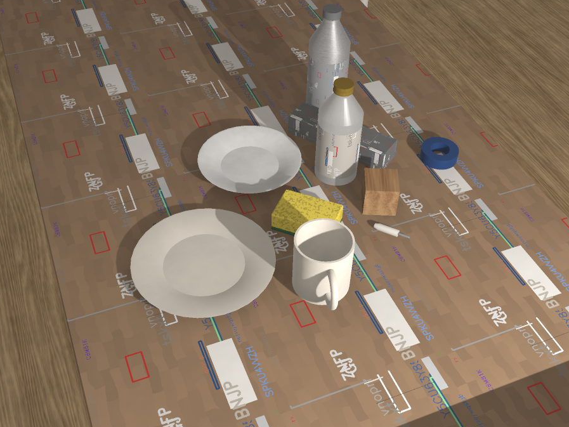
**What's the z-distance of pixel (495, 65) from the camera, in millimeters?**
2668 millimetres

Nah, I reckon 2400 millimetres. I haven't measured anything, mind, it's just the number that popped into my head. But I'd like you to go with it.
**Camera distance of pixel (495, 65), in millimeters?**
2668 millimetres

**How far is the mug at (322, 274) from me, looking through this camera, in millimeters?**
921 millimetres

